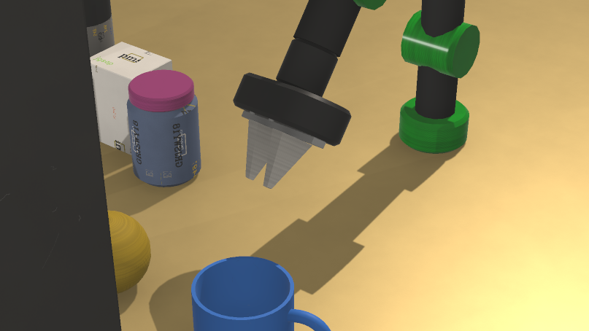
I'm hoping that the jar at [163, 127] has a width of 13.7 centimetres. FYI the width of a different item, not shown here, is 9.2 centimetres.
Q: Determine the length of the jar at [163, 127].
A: 11.5 centimetres
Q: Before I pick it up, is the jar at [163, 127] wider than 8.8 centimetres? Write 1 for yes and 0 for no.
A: 0
